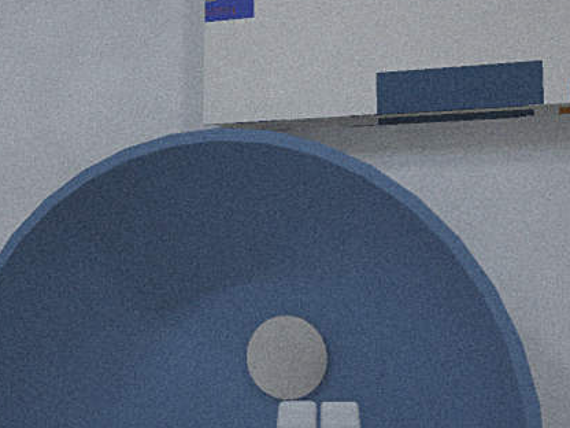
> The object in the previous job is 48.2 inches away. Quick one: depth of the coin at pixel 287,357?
About 5.1 inches
